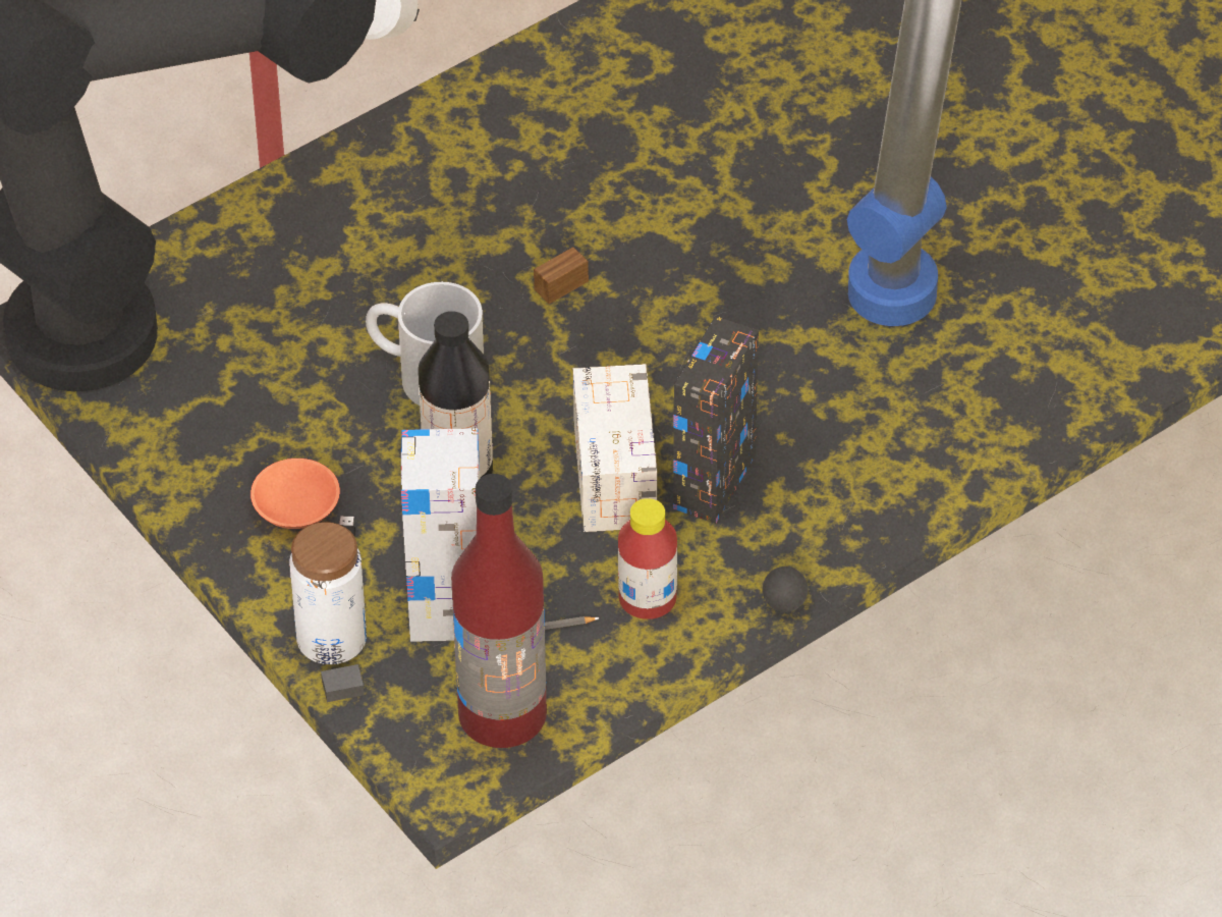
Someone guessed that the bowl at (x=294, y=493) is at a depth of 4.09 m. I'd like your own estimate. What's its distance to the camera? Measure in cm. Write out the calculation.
Physical span ≈ 7.8 cm
Edge pixels: (251, 493), (338, 493)
Apparent span = 338 − 251 = 87 px
Focal length ≈ 4780 px
Depth = focal length × physical span ÷ apparent span = 4780 × 7.8 ÷ 87 = 428.6 cm
